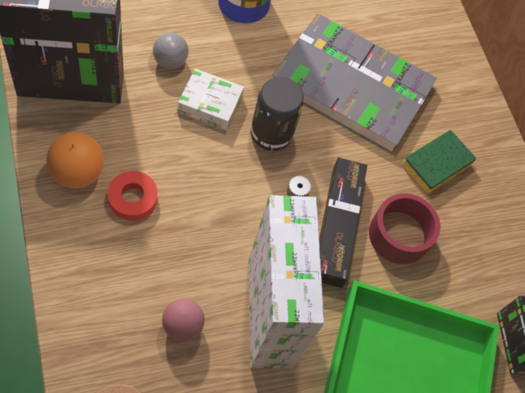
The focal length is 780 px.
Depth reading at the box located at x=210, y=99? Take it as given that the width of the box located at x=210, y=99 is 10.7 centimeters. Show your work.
Actual size = 10.7 cm (your figure)
Edges: (184, 89), (236, 109)
Apparent size = √((236 − 184)² + (109 − 89)²) = 56 px
Distance from the camera = focal length × actual size ÷ apparent size = 780 × 10.7 ÷ 56 = 149.0 cm
